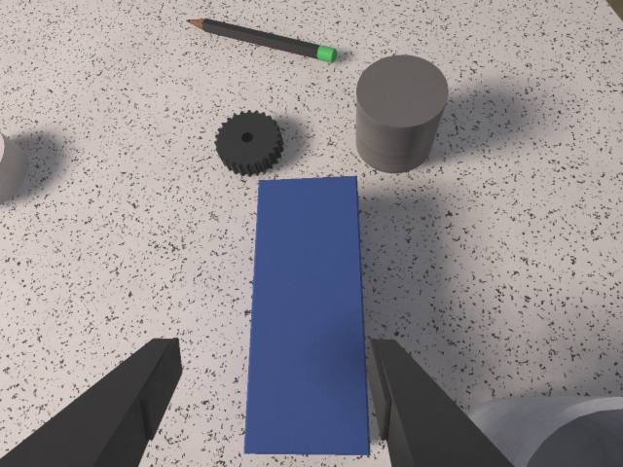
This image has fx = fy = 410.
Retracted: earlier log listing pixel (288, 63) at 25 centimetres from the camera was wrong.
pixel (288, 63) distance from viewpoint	26.7 centimetres
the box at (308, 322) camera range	16.8 centimetres
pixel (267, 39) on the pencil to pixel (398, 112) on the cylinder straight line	12.2 centimetres
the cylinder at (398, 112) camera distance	19.3 centimetres
